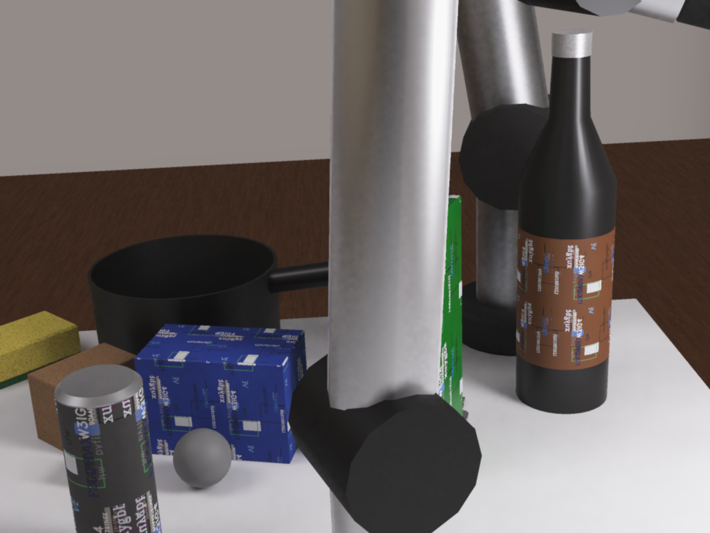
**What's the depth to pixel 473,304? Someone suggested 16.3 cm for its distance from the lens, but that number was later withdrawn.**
approximately 97.7 cm

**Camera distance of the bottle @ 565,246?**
approximately 79.3 cm

